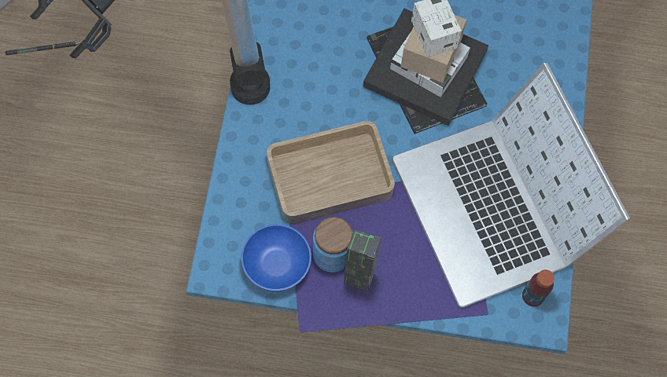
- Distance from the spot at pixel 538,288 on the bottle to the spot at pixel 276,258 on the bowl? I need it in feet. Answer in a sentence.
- The Euclidean distance from the spot at pixel 276,258 on the bowl to the spot at pixel 538,288 on the bottle measures 1.6 ft.
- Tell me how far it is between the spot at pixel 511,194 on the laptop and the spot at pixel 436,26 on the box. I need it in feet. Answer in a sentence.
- Going straight from the spot at pixel 511,194 on the laptop to the spot at pixel 436,26 on the box covers 1.2 ft.
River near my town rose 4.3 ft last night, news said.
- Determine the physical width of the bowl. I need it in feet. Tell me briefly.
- Width-wise, the bowl comes in at 0.4 ft.
